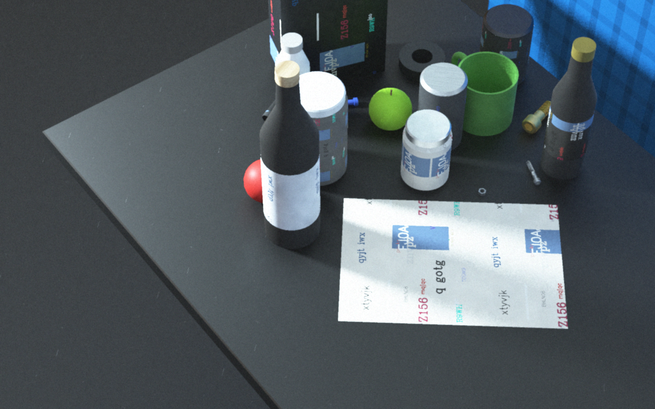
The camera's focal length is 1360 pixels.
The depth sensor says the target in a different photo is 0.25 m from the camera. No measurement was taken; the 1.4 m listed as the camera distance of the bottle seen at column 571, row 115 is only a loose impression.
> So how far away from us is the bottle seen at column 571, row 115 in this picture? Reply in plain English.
Approximately 1.83 m.
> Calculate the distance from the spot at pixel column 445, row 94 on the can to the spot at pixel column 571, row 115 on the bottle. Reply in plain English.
Just about 0.17 m.
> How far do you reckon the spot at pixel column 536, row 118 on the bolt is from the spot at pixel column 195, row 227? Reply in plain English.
My estimate is 0.52 m.
